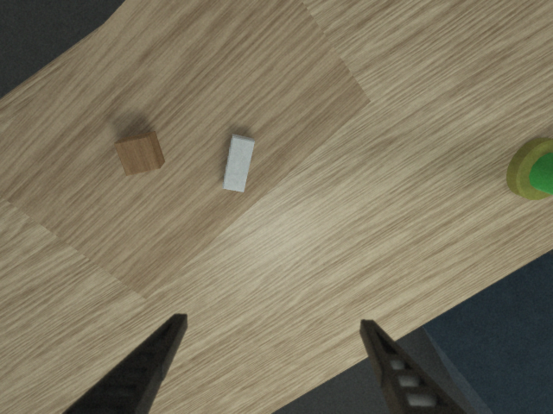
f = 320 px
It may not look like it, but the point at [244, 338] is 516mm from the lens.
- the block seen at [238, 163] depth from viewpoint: 391mm.
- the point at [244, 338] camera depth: 516mm.
